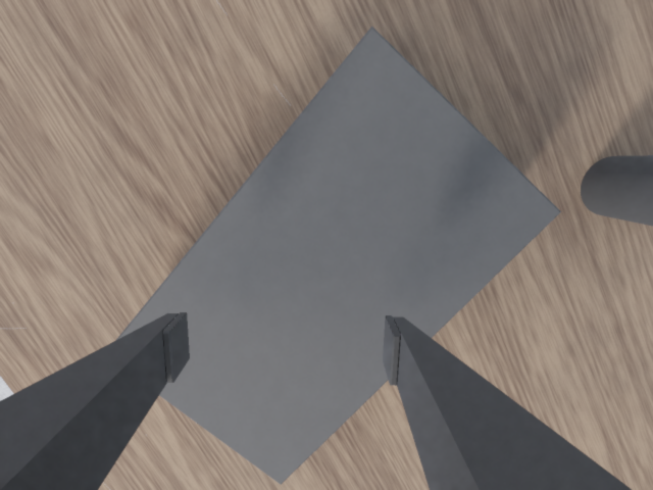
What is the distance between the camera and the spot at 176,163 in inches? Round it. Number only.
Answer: 7
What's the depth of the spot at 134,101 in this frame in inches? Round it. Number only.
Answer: 7
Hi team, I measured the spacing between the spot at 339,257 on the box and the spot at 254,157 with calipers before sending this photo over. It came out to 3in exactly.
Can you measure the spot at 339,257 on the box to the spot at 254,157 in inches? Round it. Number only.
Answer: 3
